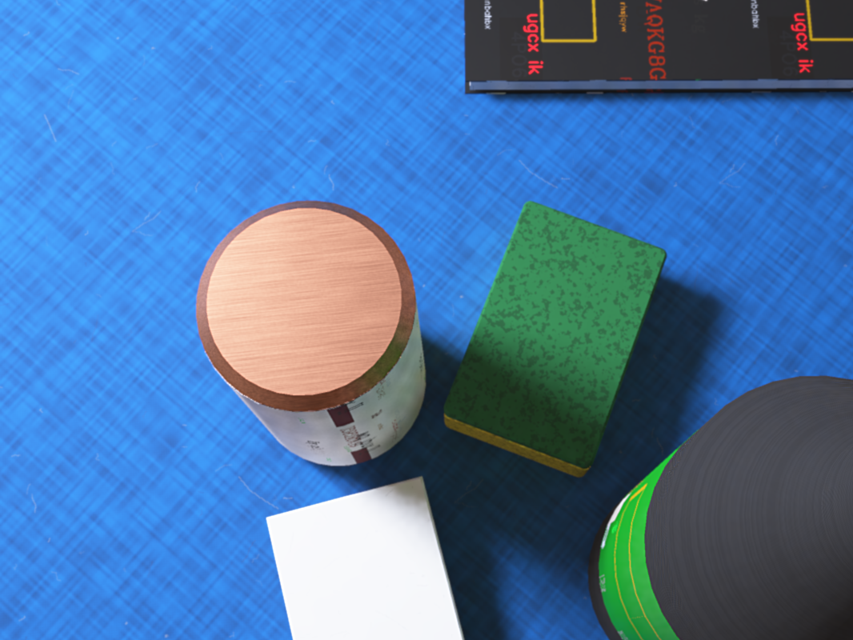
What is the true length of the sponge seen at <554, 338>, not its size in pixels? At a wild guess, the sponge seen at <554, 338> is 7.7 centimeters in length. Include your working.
Depth ≈ 47.0 cm
Endpoints: (512, 451), (597, 224)
Apparent size = √((597 − 512)² + (451 − 224)²) = 242 px
Focal length ≈ 1250 px
Real size = depth × apparent size ÷ focal length = 47.0 × 242 ÷ 1250 = 9.1 cm
